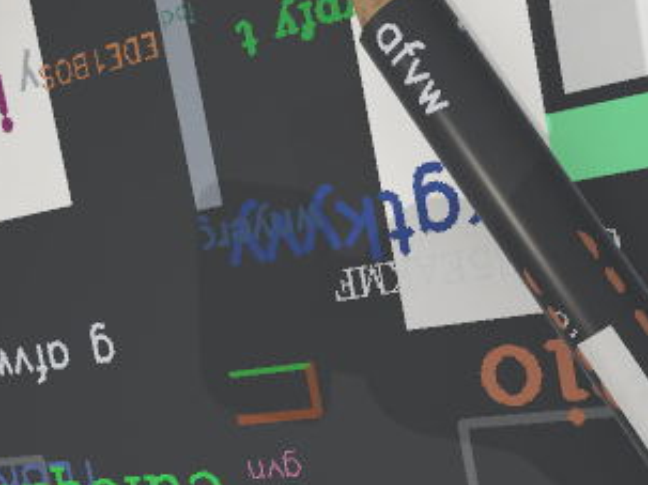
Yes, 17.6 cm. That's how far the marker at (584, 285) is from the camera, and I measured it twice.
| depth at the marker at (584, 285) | 17.6 cm |
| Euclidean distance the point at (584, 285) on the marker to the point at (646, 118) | 4.4 cm |
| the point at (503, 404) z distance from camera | 20.9 cm |
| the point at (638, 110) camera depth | 18.9 cm |
